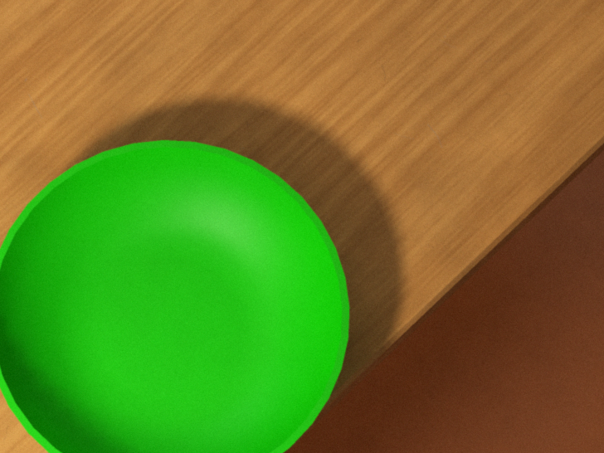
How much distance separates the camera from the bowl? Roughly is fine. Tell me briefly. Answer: Approximately 27 in.
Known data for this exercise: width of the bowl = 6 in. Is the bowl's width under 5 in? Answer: no
